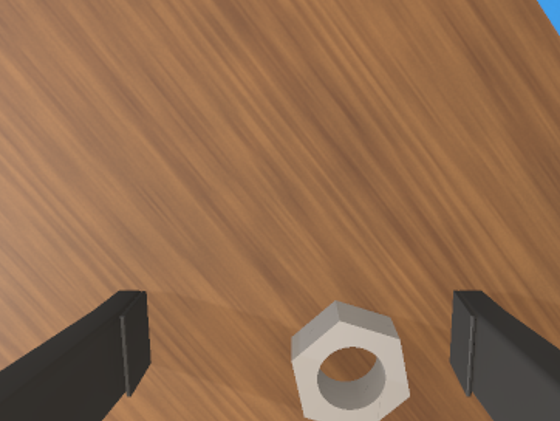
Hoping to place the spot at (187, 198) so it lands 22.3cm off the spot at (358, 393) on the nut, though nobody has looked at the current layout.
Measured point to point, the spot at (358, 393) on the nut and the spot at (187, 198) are 8cm apart.
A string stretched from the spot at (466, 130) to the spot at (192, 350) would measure 10.9cm.
